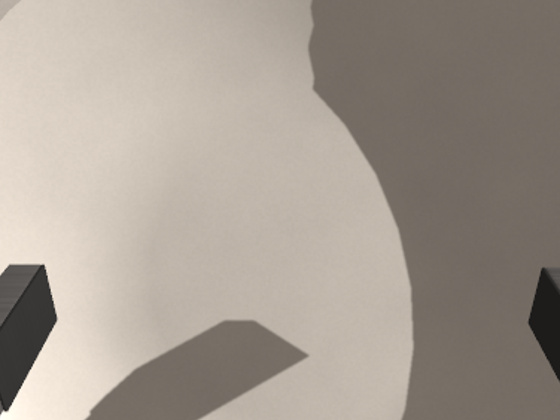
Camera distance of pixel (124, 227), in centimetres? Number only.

14

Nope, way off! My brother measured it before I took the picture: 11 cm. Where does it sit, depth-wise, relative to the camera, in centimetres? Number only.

11

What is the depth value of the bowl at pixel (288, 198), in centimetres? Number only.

11

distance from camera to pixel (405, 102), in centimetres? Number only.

11

